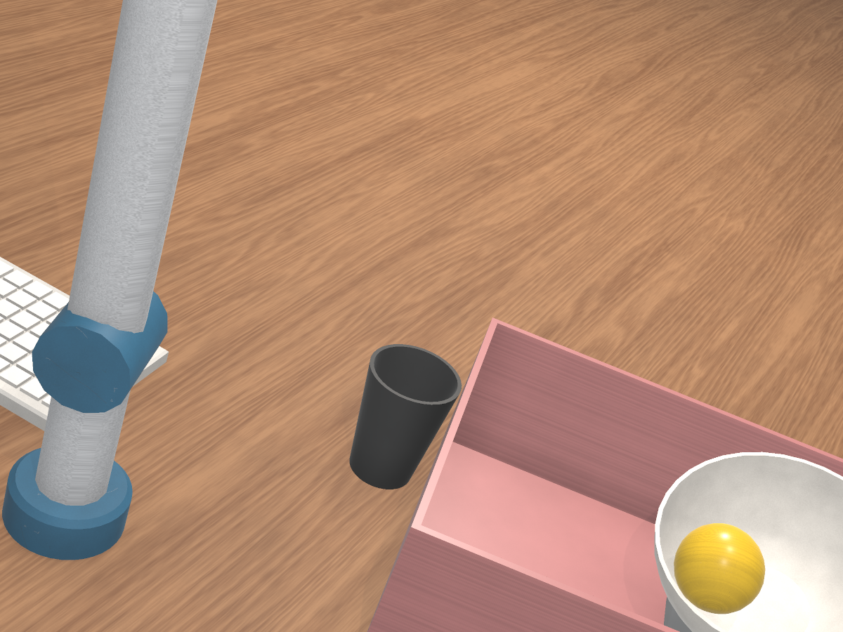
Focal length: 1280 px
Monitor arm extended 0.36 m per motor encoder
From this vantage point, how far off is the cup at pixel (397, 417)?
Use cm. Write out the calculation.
Physical size: about 6.0 cm
Edges: (362, 396), (433, 437)
Apparent size = sqrt((433 - 362)^2 + (437 - 396)^2) = 82 px
Depth = focal length * physical size / apparent size = 1280 * 6.0 / 82 = 93.7 cm
